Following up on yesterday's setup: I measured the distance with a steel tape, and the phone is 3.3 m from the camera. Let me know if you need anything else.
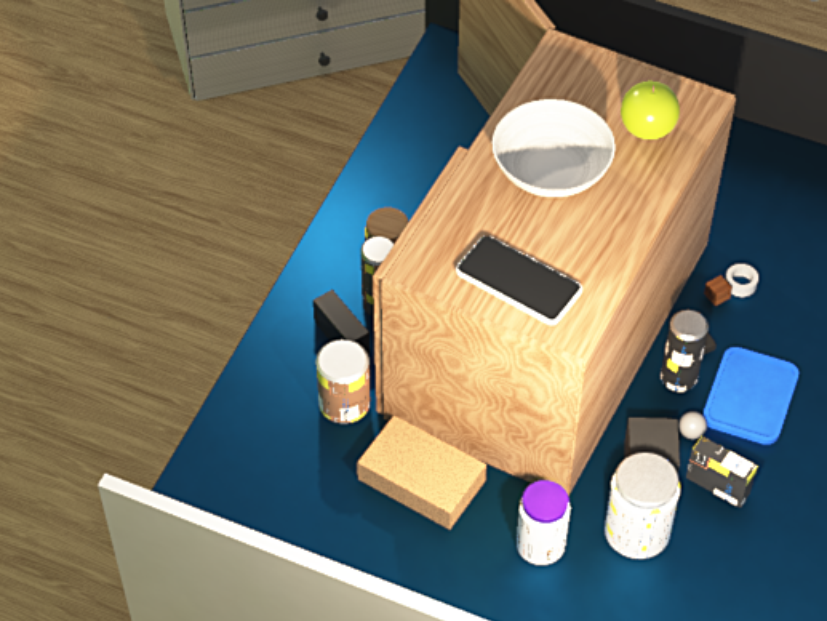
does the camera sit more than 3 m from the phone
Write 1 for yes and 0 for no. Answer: 1
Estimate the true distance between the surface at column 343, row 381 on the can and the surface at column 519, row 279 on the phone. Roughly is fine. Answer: The vector from the surface at column 343, row 381 on the can to the surface at column 519, row 279 on the phone has a length of 0.4 m.
